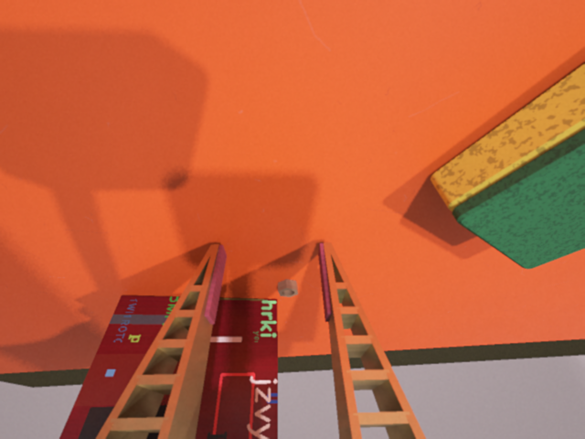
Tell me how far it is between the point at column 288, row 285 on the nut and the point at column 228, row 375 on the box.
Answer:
approx 6.6 cm
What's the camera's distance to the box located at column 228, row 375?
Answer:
Looks like 15.6 cm.
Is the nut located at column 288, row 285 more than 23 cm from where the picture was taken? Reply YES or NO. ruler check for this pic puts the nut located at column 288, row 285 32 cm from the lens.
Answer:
YES
